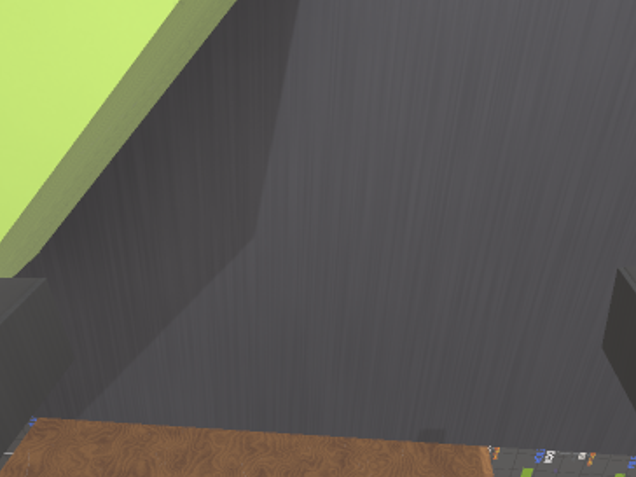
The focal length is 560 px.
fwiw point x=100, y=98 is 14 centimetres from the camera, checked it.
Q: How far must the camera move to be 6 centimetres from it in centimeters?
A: 8 centimetres
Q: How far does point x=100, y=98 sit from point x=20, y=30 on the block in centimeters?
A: approximately 2 centimetres
